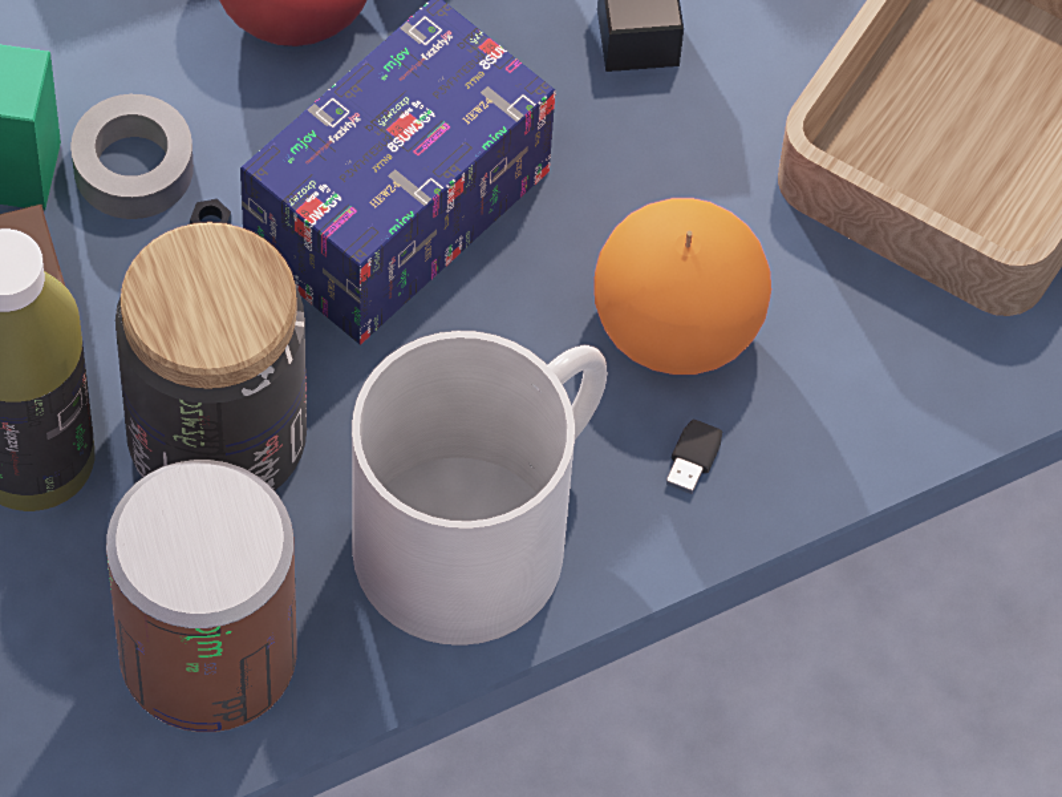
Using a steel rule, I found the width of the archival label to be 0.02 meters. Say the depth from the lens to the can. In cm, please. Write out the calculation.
Physical size ≈ 7.3 cm
Opposite edges: (112, 599), (295, 593)
Apparent size = √((295 − 112)² + (599 − 593)²) = 183 px
Focal length ≈ 4320 px
Distance = focal length × physical size / apparent size = 4320 × 7.3 / 183 = 172.3 cm
